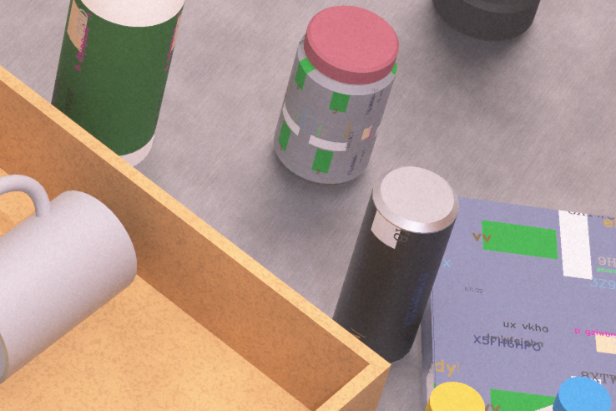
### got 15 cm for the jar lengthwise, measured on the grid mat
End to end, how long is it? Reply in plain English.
15 cm.

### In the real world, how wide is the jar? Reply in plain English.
8 cm wide.

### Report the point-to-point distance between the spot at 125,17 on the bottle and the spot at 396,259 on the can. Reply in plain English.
Straight line: 28 cm.

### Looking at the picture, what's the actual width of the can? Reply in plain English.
7 cm

